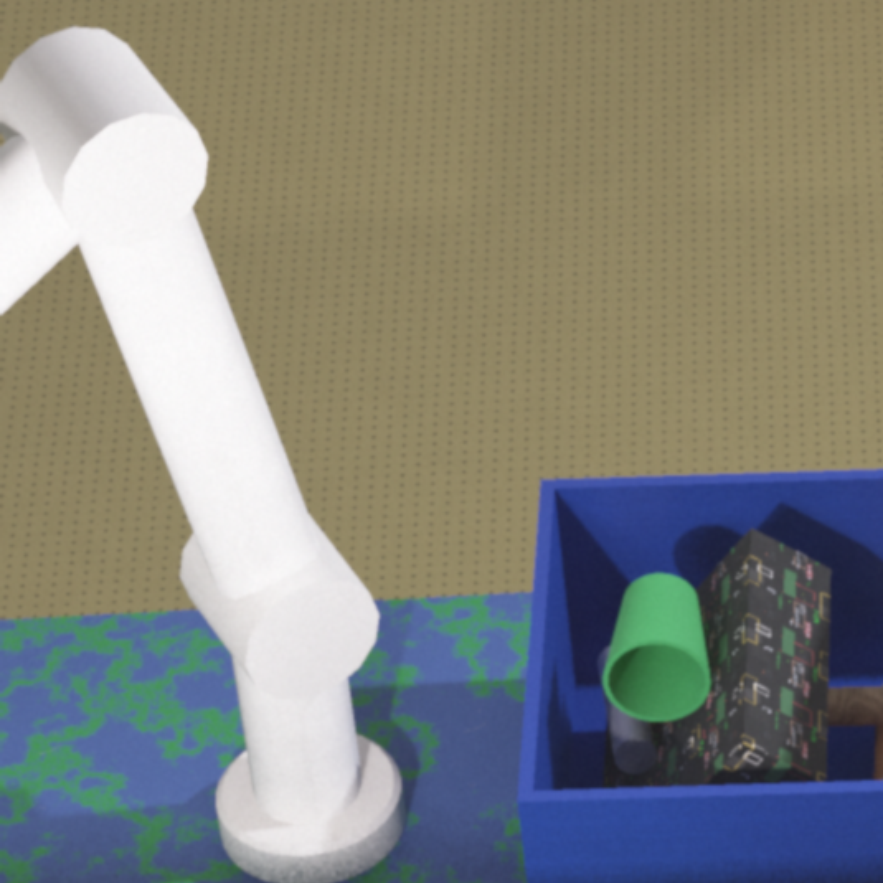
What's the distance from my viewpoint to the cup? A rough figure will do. around 4 m
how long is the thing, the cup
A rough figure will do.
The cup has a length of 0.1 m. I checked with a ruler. 0.1 m
